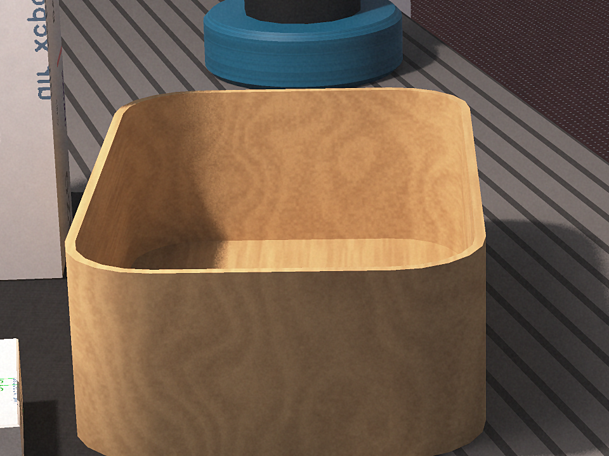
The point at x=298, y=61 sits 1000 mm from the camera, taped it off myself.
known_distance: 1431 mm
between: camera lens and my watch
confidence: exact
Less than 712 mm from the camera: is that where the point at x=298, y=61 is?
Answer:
no
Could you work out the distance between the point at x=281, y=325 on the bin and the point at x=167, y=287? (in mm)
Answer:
33
